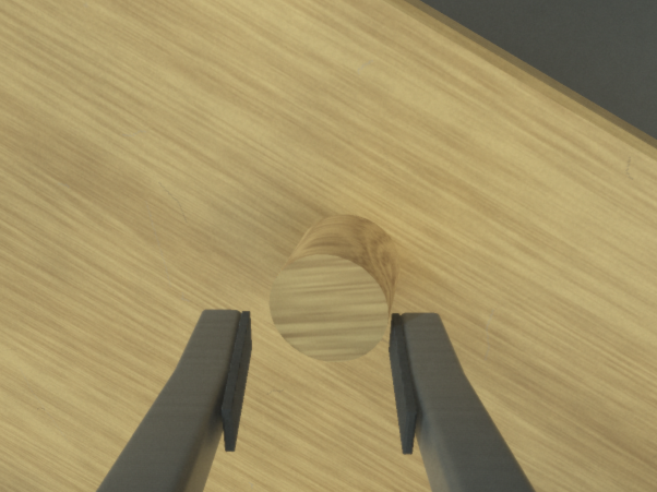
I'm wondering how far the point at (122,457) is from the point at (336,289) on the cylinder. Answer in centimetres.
~5.4cm
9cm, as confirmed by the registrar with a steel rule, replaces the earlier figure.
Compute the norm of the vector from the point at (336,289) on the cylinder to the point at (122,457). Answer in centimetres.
9cm
